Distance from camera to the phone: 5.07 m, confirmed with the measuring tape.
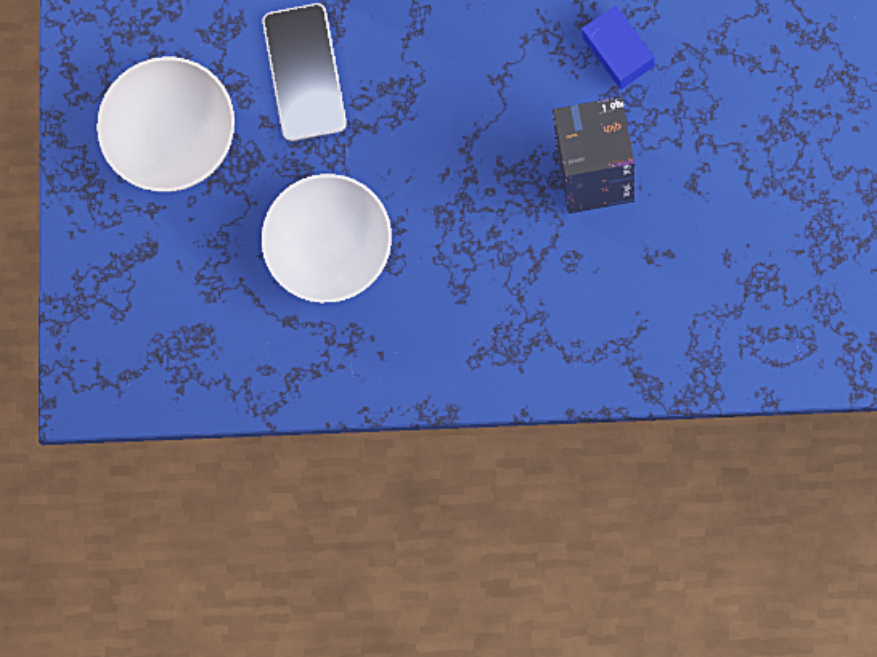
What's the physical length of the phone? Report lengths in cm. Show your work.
Depth ≈ 507.0 cm (from the question)
Edges: (293, 9), (316, 135)
Size in pixels = √((316 - 293)² + (135 - 9)²) = 128 px
Focal length ≈ 3700 px
True size = depth · size in pixels / focal length = 507.0 · 128 / 3700 = 17.5 cm
